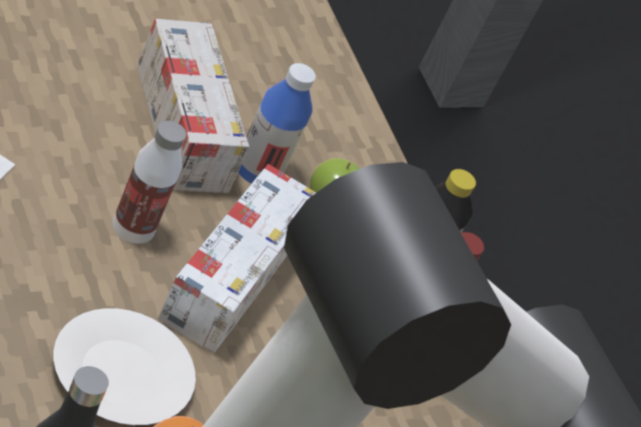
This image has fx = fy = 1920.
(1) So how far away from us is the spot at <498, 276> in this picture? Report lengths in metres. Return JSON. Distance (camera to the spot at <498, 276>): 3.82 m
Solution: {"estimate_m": 3.82}
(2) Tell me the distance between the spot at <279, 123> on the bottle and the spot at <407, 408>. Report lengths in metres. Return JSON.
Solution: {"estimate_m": 0.39}
